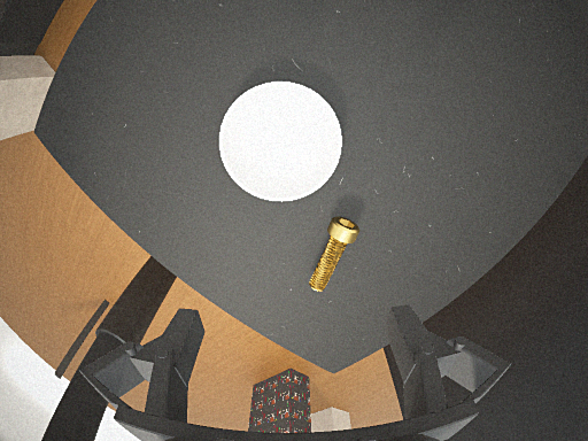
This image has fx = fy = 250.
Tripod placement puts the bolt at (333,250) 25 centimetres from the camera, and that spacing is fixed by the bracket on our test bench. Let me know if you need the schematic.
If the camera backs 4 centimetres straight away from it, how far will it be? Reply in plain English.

That comes to 29 centimetres.

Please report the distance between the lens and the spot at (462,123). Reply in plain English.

It's 21 centimetres away.

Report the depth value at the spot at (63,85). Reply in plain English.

19 centimetres from the camera.

